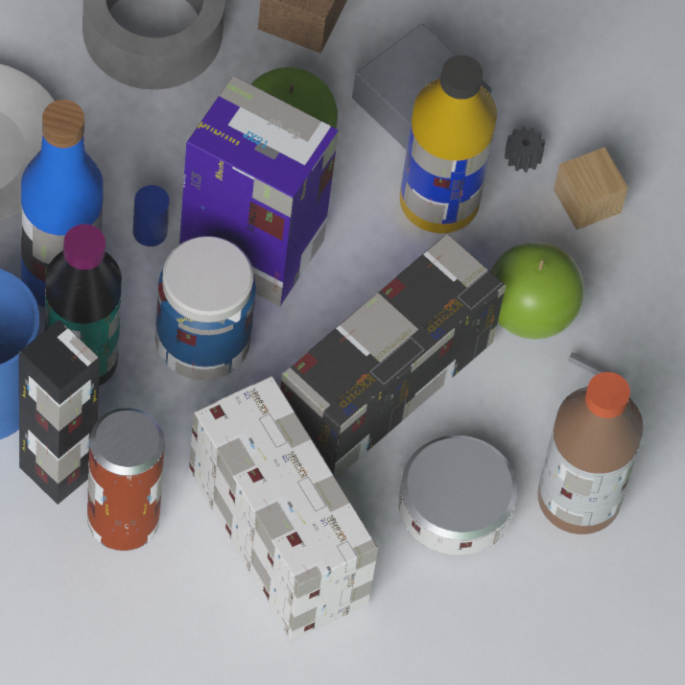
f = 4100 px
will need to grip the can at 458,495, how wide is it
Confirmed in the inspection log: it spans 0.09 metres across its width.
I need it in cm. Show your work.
Real size = 9.0 cm (from the question)
Answer: 9.0 cm
